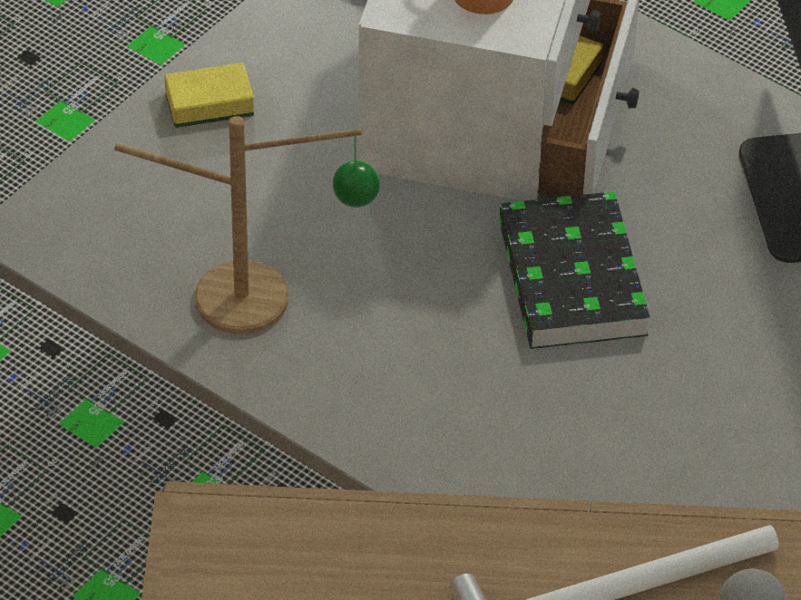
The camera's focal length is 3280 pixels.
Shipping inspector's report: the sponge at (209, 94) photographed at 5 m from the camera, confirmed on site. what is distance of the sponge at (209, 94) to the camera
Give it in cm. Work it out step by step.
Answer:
Distance from the camera ~ 500.0 cm (your figure)
There's nothing to calculate: the depth is 500.0 cm.
